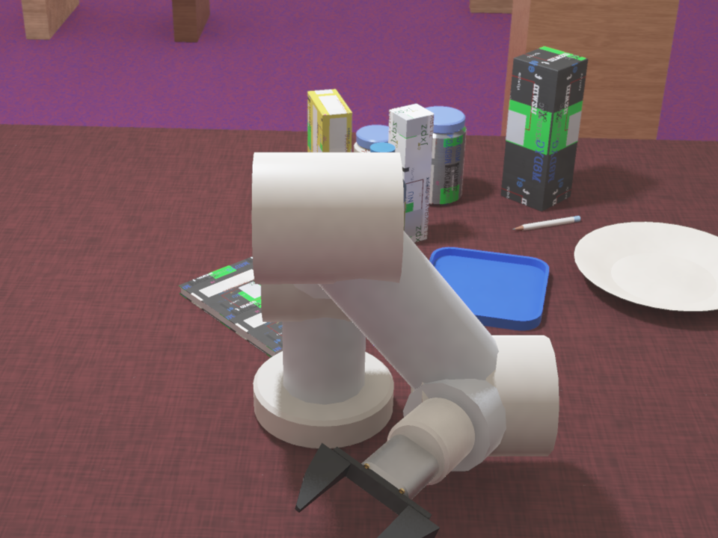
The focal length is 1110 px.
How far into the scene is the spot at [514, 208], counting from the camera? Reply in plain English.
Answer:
I'd estimate 155.9 centimeters.
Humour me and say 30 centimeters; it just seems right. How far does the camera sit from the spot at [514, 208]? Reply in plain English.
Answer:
Looks like 155.9 centimeters.
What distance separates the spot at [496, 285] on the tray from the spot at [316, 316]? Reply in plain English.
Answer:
Roughly 38.7 centimeters in a straight line.
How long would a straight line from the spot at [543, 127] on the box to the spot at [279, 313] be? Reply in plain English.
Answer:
Approximately 61.2 centimeters.
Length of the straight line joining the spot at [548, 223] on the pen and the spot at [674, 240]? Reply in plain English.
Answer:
I'd say 16.5 centimeters.
